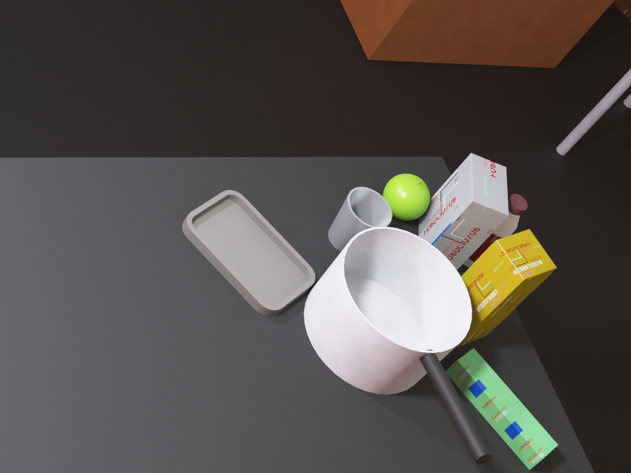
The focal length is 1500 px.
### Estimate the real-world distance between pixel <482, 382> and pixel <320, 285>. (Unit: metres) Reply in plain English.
A string stretched from pixel <482, 382> to pixel <320, 285> would measure 0.27 m.

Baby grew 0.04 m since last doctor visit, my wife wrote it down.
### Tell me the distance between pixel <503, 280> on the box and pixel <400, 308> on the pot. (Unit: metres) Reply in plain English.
As the crow flies, pixel <503, 280> on the box to pixel <400, 308> on the pot is 0.17 m.

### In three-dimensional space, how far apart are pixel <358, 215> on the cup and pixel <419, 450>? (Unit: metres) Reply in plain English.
The 3D distance between pixel <358, 215> on the cup and pixel <419, 450> comes to 0.36 m.

